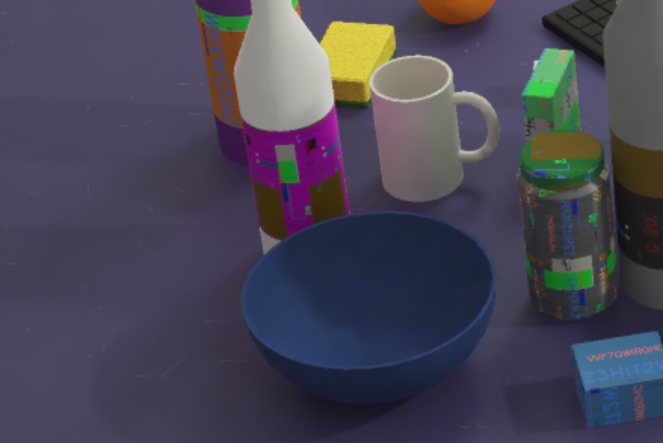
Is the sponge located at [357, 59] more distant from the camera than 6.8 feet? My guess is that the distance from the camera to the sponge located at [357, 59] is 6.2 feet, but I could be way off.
Yes.
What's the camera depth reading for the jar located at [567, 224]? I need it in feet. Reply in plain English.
Around 6.9 feet.
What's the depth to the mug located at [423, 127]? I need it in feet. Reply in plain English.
That's 7.5 feet.
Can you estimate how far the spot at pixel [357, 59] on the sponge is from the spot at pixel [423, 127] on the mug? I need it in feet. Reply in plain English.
I get 0.6 feet.
